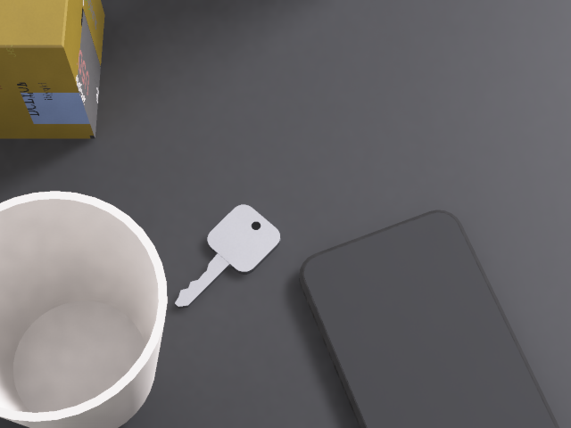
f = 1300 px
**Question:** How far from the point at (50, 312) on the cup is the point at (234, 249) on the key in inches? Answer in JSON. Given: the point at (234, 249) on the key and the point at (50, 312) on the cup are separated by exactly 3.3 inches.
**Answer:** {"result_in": 3.3}

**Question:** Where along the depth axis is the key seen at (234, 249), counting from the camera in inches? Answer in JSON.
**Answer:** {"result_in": 22.6}

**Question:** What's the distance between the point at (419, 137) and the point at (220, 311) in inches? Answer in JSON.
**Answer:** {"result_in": 4.8}

